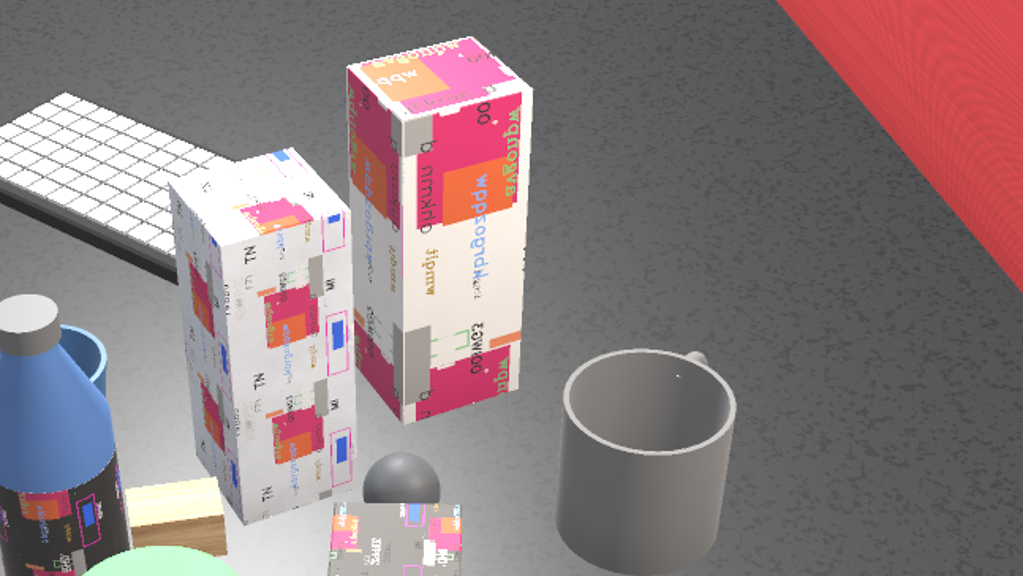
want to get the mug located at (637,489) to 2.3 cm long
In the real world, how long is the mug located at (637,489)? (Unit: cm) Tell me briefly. 12.4 centimetres, roughly.
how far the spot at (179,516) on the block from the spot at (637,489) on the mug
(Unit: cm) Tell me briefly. 24.3 centimetres
